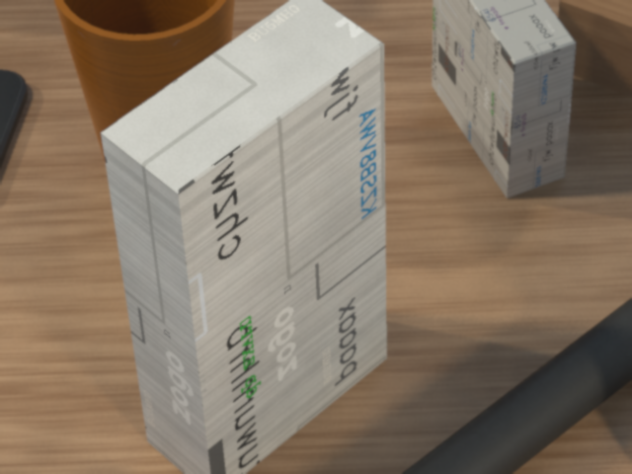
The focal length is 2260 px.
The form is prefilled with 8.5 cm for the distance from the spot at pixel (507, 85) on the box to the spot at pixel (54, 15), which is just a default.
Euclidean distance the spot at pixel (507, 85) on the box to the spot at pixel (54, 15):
23.1 cm.
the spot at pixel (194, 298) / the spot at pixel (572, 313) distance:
20.2 cm.
